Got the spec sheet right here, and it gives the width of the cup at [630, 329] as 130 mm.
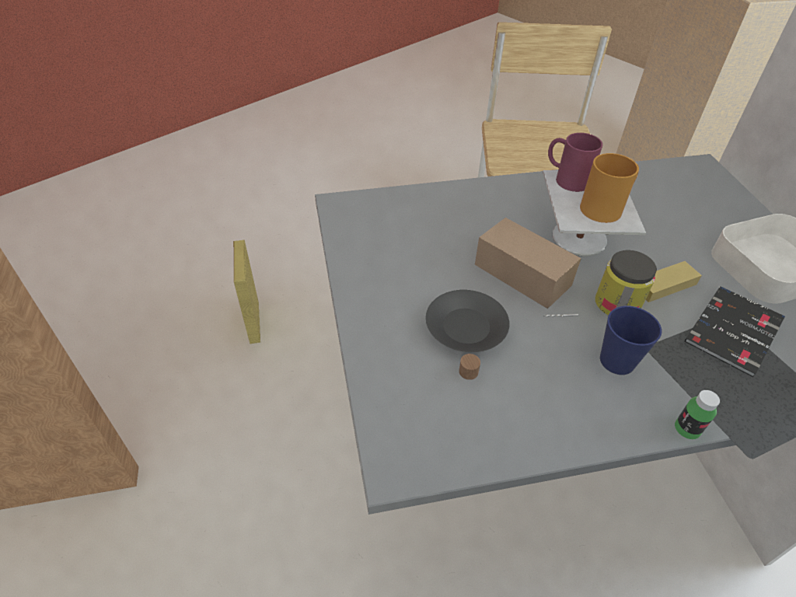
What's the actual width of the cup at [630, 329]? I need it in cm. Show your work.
Actual size = 13.0 cm, as given
There's nothing to calculate: the width is 13.0 cm.
